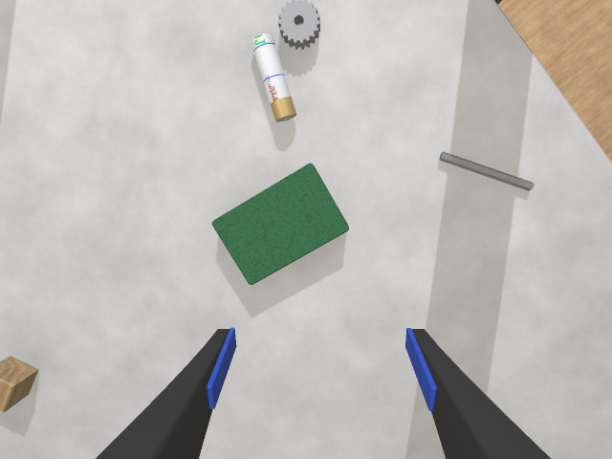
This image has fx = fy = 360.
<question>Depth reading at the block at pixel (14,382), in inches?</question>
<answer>It's 13 inches away.</answer>
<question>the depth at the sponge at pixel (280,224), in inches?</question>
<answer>Somewhere near 12 inches.</answer>
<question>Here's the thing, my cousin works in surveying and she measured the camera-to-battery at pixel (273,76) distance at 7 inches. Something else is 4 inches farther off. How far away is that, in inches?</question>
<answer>It works out to 11 inches.</answer>
